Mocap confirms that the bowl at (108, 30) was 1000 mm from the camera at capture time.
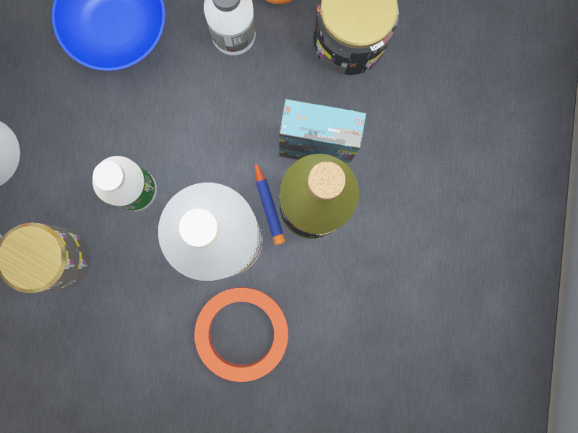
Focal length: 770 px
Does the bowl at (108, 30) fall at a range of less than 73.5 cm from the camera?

No.

